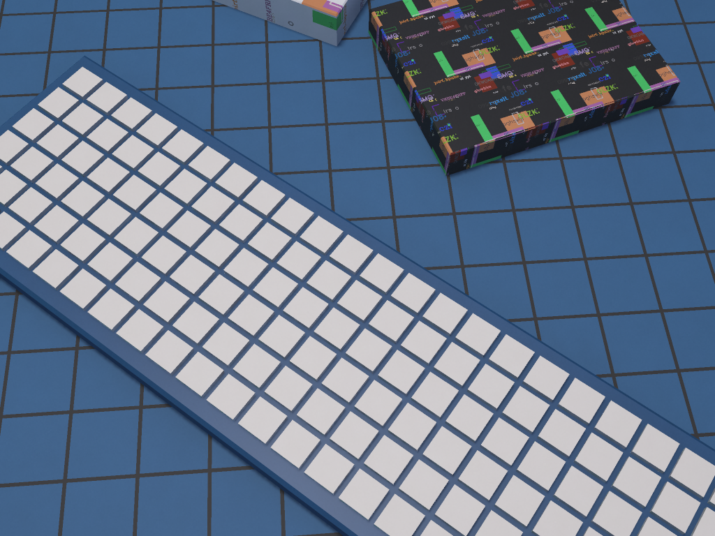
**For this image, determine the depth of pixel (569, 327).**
42.1 cm

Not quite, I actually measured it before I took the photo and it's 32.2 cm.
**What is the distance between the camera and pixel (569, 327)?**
32.2 cm

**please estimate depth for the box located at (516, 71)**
36.3 cm

